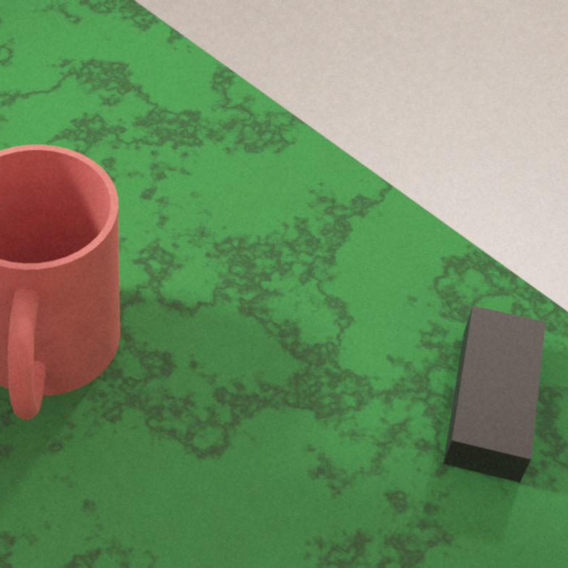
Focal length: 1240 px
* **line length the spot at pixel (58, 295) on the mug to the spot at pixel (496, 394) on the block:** 19.4 centimetres
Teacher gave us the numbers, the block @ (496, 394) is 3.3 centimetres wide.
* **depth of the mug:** 46.6 centimetres
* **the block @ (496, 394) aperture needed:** 3.3 centimetres
